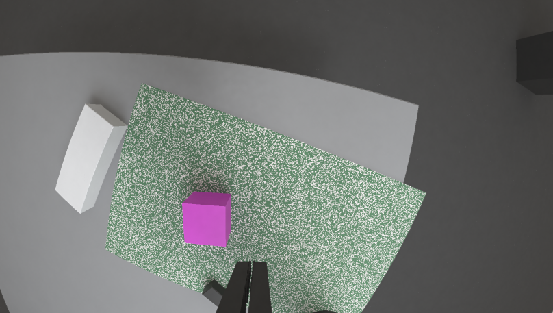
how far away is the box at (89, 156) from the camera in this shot 302 mm
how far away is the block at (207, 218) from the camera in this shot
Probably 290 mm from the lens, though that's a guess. 304 mm
